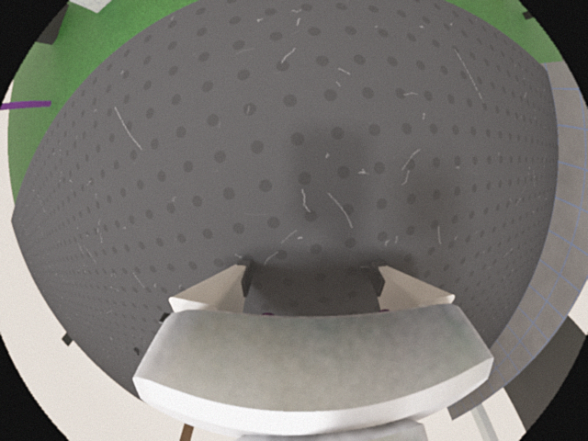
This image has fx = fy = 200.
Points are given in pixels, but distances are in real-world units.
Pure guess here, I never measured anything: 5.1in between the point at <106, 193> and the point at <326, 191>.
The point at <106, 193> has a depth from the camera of 3.5in.
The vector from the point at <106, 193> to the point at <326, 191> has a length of 5.7in.
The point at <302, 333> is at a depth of 1.5in.
